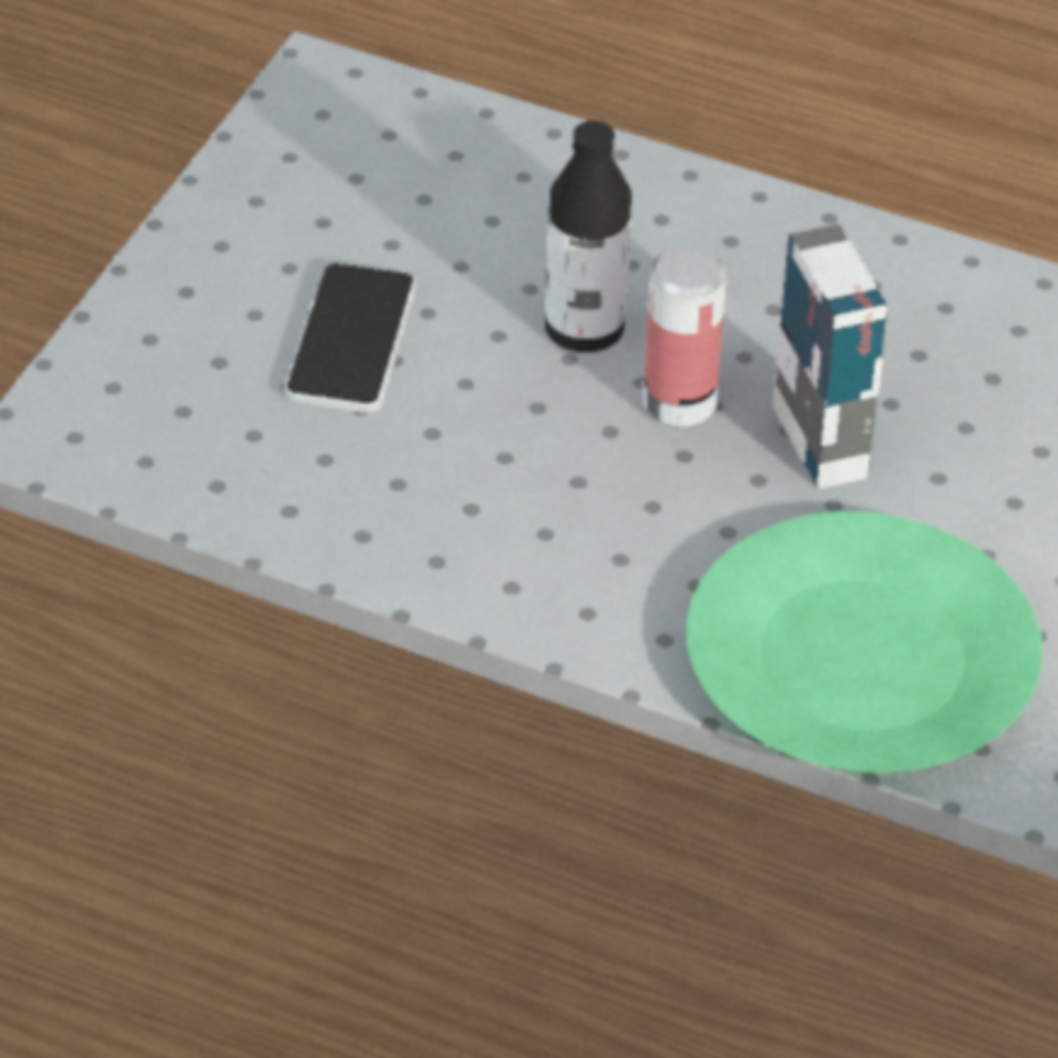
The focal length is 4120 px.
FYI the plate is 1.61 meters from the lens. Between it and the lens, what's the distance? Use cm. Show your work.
Distance ~ 161.0 cm (from the question)
There's nothing to calculate: the depth is 161.0 cm.
